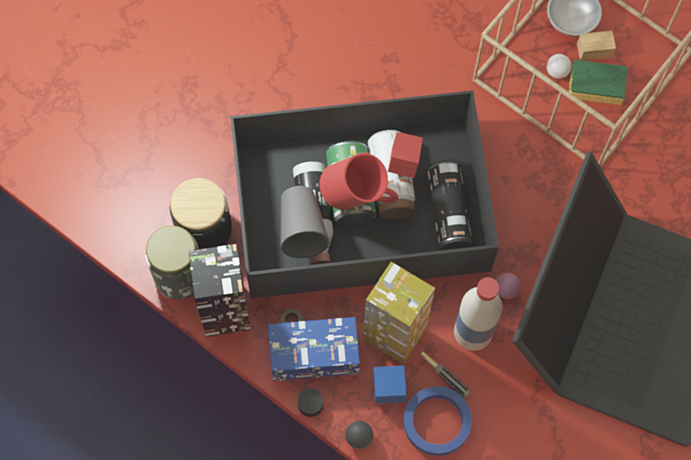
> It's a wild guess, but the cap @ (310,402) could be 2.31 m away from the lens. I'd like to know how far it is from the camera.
around 2.24 m
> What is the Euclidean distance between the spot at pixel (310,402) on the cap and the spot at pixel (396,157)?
around 0.4 m
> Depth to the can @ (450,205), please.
around 2.32 m
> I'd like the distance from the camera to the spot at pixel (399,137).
around 2.31 m
